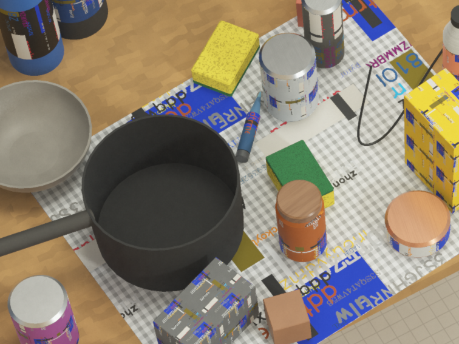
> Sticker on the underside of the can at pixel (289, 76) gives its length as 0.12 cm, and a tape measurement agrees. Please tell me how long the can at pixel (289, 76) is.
That 0.12 cm doesn't fit this picture. I'd estimate 0.12m.
